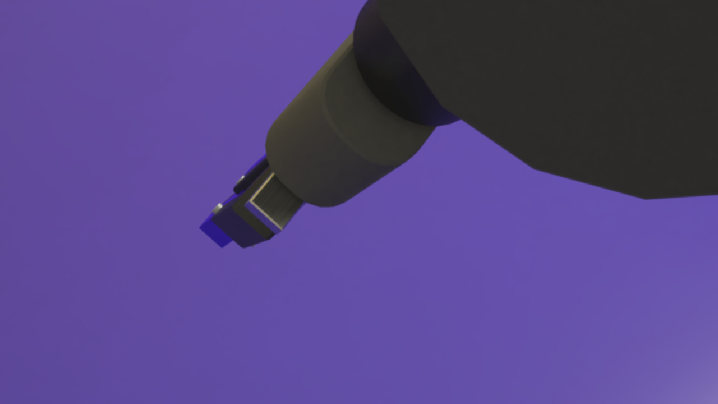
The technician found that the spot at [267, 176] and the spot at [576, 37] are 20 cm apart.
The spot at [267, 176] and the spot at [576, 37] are 20 cm apart.
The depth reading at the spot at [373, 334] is 82.8 cm.
